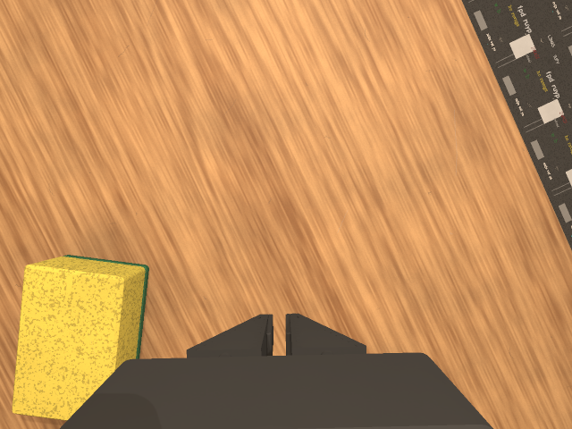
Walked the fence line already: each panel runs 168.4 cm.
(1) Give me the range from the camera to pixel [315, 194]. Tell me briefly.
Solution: The range from the camera to pixel [315, 194] is 24.8 cm.
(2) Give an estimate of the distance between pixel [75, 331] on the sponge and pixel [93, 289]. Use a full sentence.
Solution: The Euclidean distance from pixel [75, 331] on the sponge to pixel [93, 289] measures 3.1 cm.
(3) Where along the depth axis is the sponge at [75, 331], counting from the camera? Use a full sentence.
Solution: The distance between the lens and the sponge at [75, 331] is 21.3 cm.
